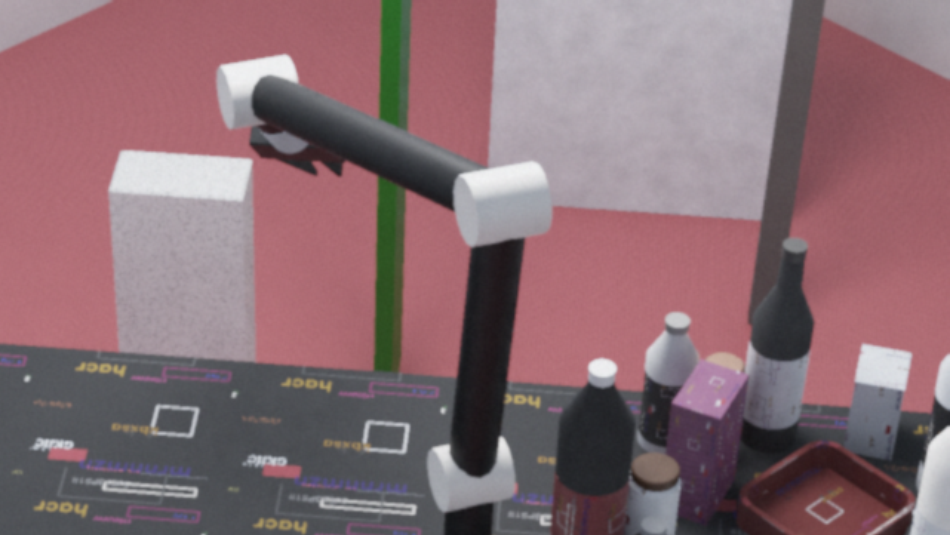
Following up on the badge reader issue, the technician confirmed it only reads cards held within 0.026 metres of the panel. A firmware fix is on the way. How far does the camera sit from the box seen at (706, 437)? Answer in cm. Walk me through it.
Actual size ≈ 19.6 cm
Edges: (691, 518), (714, 363)
Apparent size = √((714 − 691)² + (518 − 363)²) = 157 px
Focal length ≈ 2550 px
Depth = focal length × actual size / apparent size = 2550 × 19.6 / 157 = 318.3 cm
